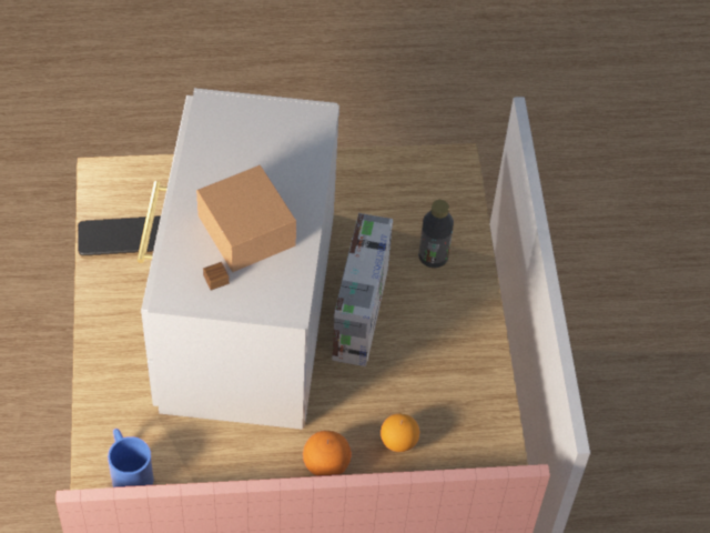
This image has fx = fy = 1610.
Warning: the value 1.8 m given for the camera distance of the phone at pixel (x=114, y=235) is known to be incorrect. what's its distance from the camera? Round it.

About 2.9 m

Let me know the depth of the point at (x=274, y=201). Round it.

About 2.5 m

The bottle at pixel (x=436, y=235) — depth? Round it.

About 2.8 m

